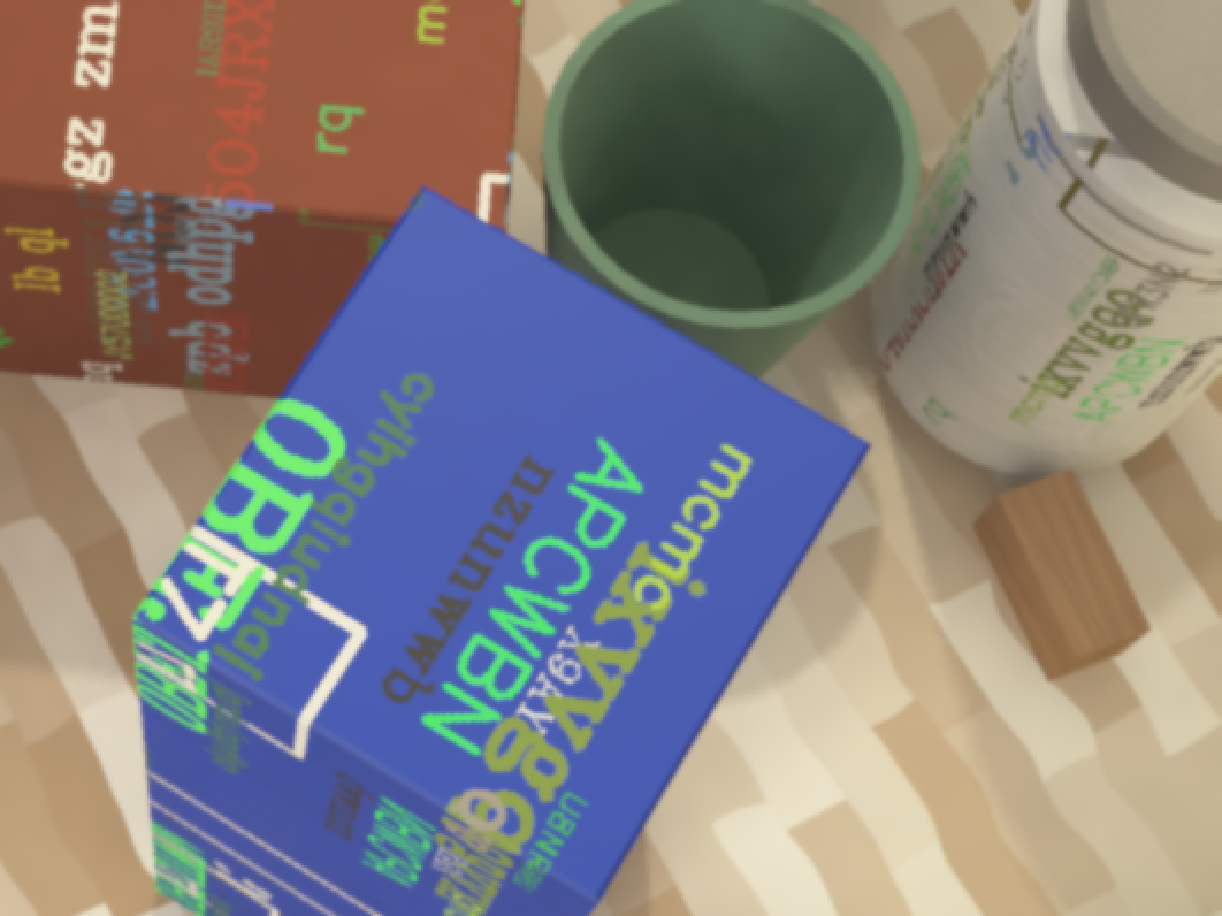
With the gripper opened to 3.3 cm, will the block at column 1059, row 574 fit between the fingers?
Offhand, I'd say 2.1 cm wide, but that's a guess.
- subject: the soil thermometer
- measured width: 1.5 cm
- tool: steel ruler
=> yes
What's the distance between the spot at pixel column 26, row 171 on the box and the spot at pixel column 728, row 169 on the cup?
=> 15.8 cm
